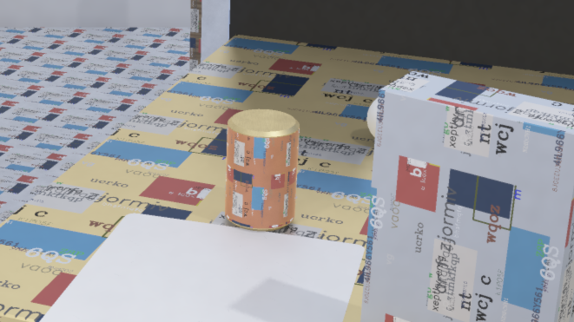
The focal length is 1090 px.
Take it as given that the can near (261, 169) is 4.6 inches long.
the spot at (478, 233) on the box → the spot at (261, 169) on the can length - 11.4 inches
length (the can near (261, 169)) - 4.6 inches
